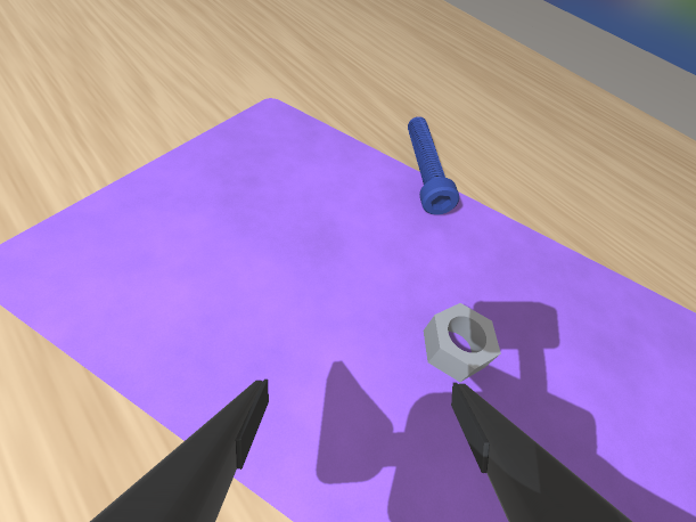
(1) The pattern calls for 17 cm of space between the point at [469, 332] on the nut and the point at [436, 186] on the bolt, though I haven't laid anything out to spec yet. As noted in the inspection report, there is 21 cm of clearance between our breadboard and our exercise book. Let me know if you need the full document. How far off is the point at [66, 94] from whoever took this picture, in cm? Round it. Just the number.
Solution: 33
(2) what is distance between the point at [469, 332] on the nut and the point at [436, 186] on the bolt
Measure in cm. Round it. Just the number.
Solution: 12
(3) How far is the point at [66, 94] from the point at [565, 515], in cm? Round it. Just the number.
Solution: 43
